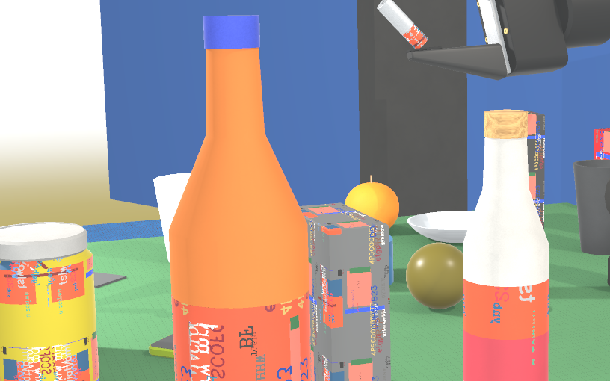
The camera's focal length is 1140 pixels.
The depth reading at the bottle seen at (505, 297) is 0.765m.
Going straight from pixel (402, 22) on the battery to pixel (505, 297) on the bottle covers 0.298m.
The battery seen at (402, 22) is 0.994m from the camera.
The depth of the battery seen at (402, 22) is 0.994m.
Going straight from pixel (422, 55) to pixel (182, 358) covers 0.454m.
